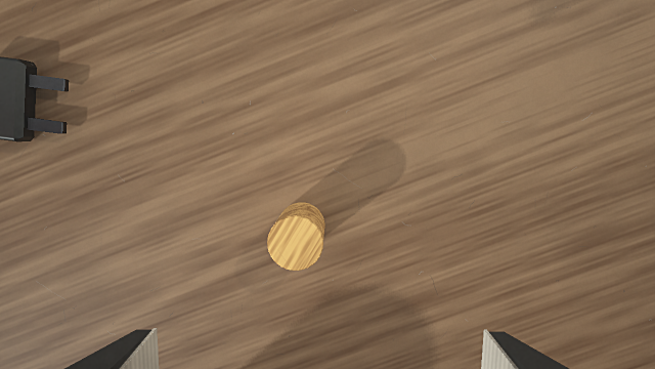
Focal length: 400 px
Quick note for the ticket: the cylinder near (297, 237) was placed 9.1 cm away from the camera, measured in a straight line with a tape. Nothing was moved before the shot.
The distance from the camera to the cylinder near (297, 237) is 9.1 cm.
